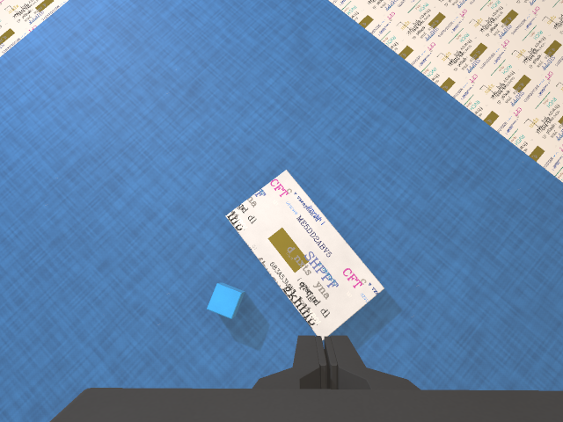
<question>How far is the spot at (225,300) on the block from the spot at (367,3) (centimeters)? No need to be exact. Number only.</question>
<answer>165</answer>
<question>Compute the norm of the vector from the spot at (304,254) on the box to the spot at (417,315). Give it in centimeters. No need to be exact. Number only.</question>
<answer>16</answer>
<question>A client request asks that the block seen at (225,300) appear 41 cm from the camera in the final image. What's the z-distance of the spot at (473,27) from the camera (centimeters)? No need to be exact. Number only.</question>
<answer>149</answer>
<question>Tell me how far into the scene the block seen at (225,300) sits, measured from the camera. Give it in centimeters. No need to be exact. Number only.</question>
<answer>38</answer>
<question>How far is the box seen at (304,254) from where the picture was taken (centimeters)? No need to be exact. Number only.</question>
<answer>40</answer>
